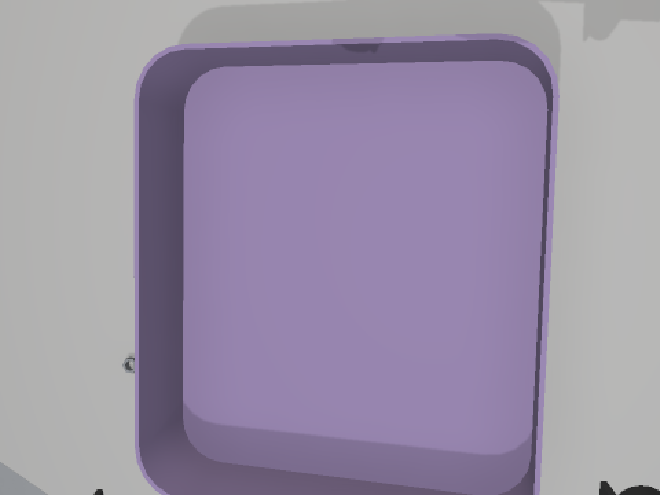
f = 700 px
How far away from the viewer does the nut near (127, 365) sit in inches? about 18.6 inches
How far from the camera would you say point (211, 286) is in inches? about 17.8 inches
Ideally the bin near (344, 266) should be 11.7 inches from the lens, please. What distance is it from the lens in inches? about 16.9 inches
